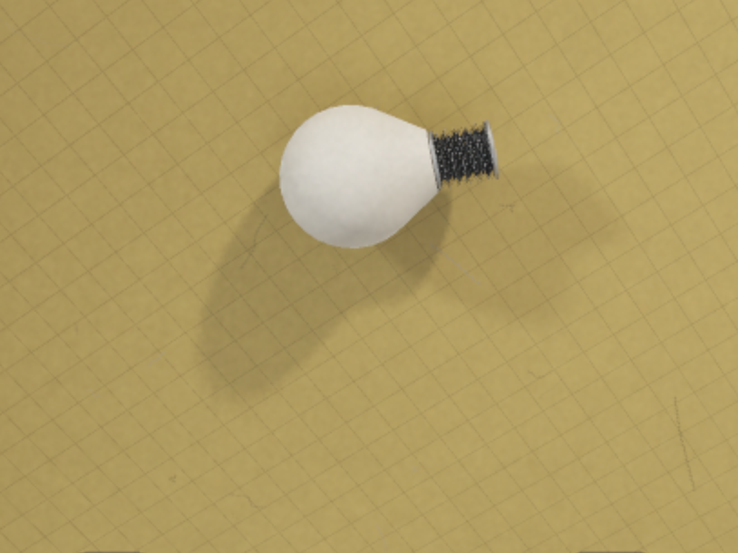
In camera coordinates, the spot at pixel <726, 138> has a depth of 0.264 metres.
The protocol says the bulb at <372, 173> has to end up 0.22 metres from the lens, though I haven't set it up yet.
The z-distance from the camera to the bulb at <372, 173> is 0.235 metres.
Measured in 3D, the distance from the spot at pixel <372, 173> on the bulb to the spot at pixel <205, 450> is 0.126 metres.
